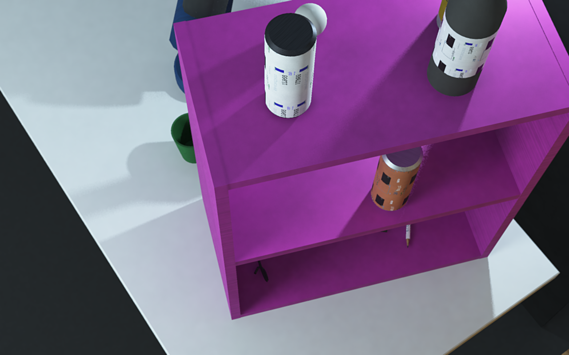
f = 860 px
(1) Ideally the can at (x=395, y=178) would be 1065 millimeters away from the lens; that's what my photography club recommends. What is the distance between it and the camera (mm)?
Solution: 1103
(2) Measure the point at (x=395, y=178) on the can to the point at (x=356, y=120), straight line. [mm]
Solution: 155
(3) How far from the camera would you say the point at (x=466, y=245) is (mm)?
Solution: 1449
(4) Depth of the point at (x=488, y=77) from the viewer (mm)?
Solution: 1006
